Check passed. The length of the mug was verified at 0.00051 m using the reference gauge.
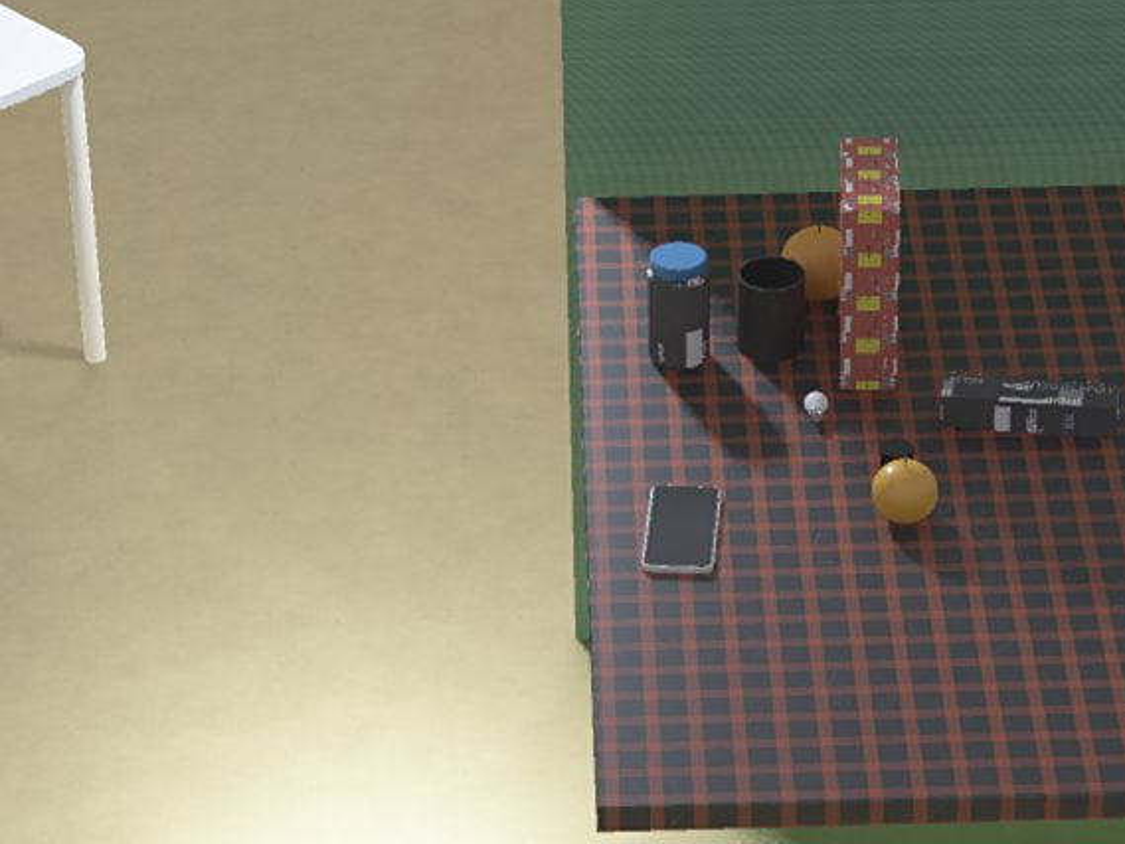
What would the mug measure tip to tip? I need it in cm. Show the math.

0.00051 m can't be right, so I'll go by the picture.
Distance: about 476.8 cm
Edge pixels: (771, 257), (771, 362)
Apparent span = 362 - 257 = 105 px
Focal length: about 4480 px
Physical span = distance * apparent span / focal length = 476.8 * 105 / 4480 = 11.2 cm
